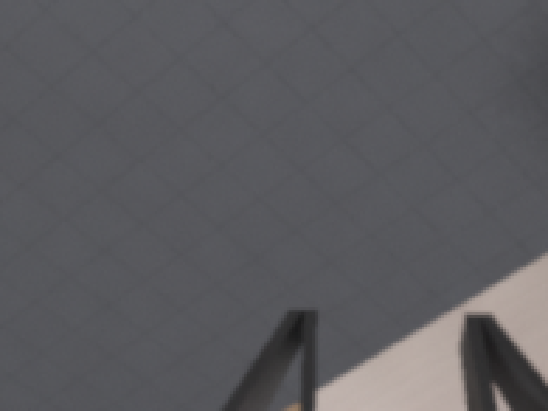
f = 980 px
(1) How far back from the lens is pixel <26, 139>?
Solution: approximately 45.1 centimetres
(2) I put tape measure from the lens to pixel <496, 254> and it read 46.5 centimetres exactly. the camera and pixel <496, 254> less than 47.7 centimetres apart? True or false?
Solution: true
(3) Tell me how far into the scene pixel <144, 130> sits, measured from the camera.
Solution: approximately 42.8 centimetres
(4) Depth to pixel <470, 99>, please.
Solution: approximately 41.3 centimetres
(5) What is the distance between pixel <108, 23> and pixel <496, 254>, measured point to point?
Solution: approximately 20.9 centimetres
